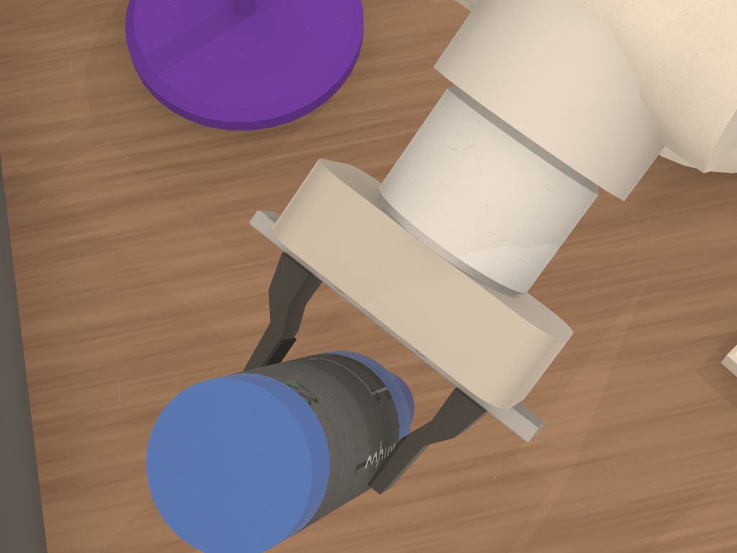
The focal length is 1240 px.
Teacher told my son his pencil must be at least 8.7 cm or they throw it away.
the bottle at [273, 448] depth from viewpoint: 34.9 cm
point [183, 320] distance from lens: 55.7 cm
